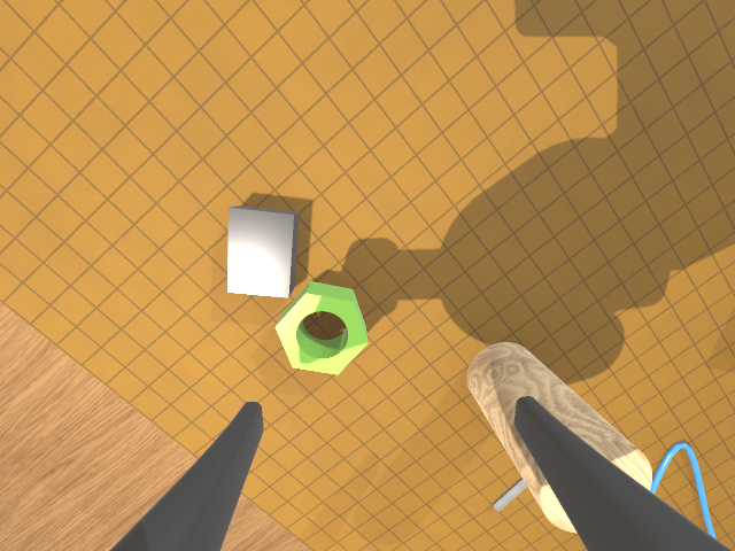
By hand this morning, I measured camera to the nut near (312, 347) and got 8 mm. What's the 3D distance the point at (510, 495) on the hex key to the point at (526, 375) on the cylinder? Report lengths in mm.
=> ~109 mm.
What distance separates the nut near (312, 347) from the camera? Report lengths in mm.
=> It looks closer to 166 mm, so I'd double-check that 8 mm.
